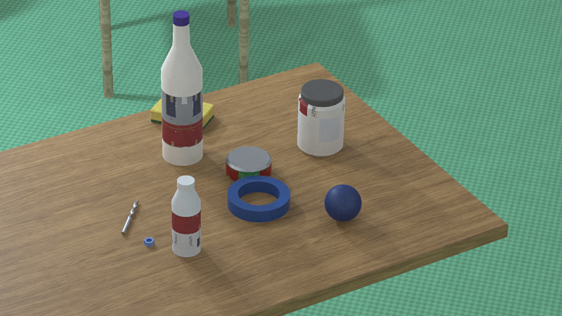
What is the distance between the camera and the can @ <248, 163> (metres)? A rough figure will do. 3.3 m, roughly.
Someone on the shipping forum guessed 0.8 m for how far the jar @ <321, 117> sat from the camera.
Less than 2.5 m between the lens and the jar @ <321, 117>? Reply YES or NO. NO.
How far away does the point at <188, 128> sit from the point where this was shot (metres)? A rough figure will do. Its depth is about 3.3 m.
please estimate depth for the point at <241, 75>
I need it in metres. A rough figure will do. That's 5 m.
